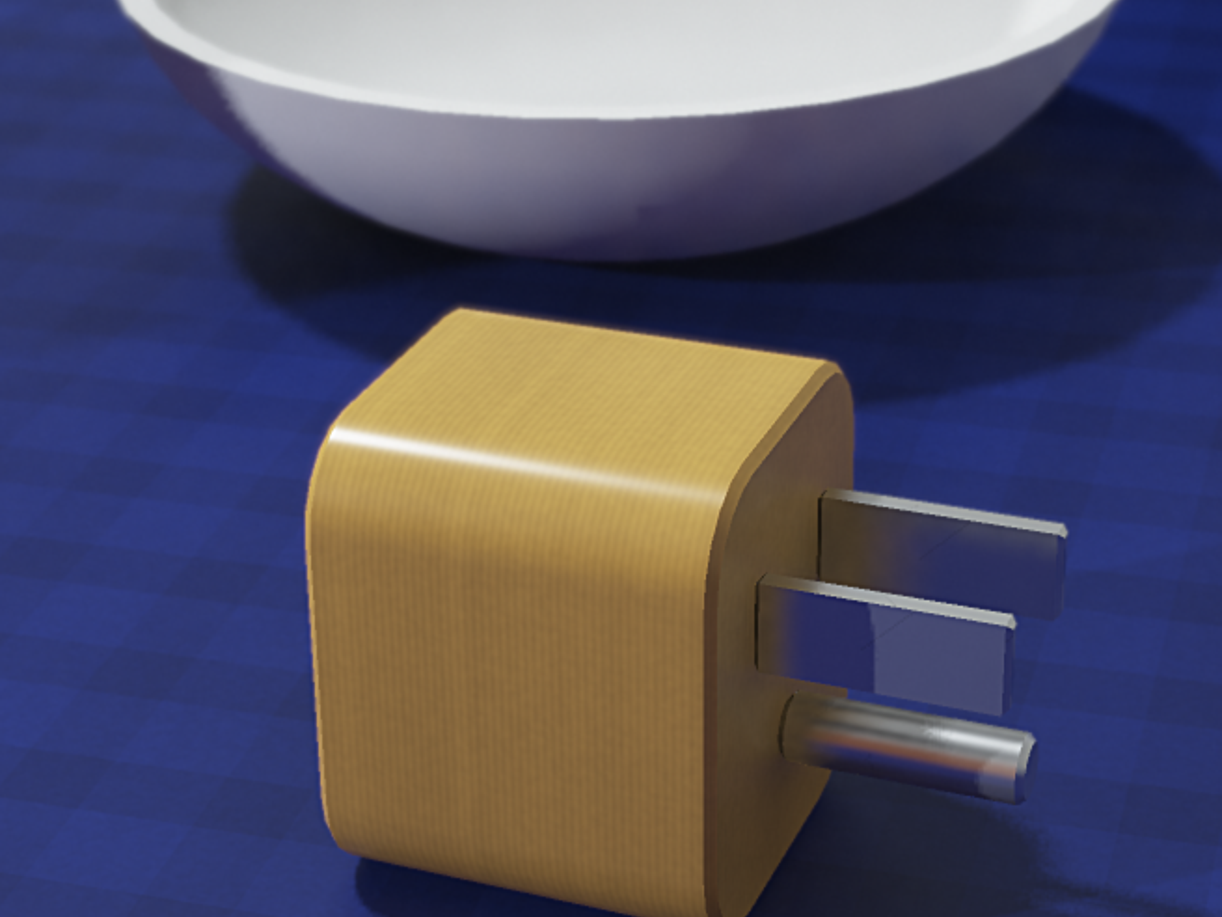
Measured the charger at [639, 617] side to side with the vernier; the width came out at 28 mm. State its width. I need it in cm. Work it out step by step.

Actual size ≈ 2.8 cm (your figure)
So the width is 2.8 cm.
